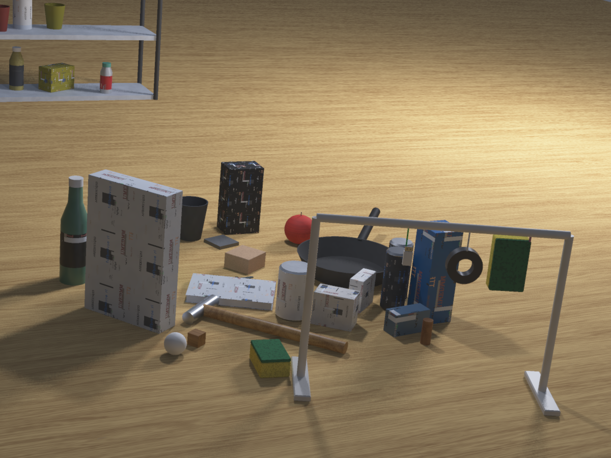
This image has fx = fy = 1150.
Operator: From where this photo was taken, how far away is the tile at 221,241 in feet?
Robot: about 9 ft
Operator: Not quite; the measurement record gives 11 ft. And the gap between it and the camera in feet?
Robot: 11 ft
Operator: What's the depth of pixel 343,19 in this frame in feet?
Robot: about 24.8 ft
